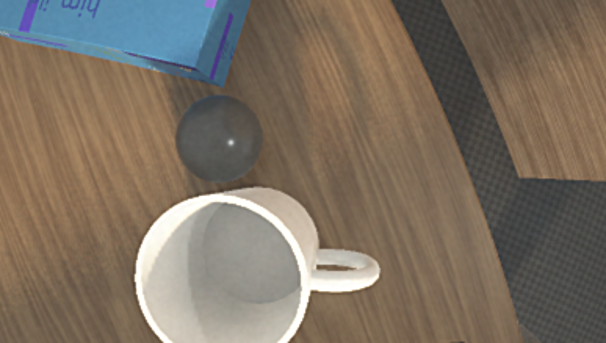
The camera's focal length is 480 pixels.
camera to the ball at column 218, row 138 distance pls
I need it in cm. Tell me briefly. Roughly 27.4cm.
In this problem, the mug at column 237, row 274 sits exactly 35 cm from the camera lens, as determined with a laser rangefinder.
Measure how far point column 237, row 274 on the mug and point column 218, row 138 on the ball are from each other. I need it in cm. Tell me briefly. I get 11.3cm.
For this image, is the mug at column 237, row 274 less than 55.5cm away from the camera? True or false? true
